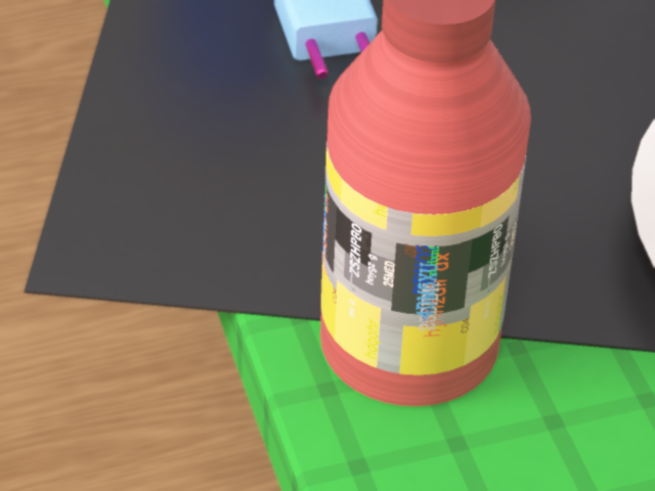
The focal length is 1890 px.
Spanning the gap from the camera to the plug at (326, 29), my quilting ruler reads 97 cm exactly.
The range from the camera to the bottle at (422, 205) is 73.4 cm.
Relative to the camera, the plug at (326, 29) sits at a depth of 97 cm.
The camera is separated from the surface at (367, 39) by 97.3 cm.
